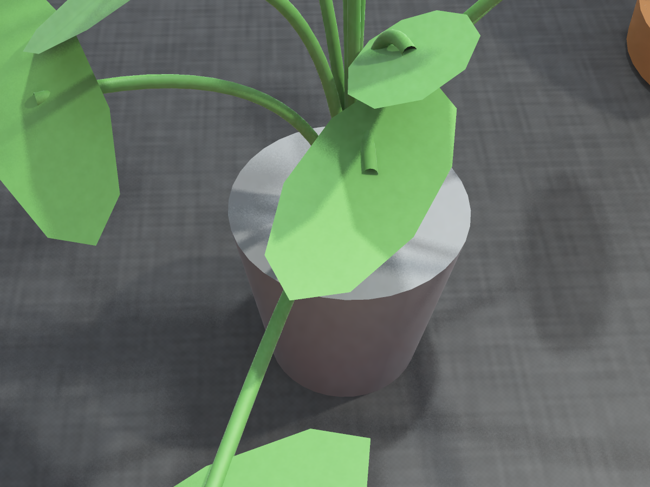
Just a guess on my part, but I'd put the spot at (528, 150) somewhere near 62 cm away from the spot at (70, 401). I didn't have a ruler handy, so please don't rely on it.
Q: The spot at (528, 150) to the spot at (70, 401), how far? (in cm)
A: 25.2 cm
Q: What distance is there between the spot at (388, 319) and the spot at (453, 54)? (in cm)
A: 12.9 cm
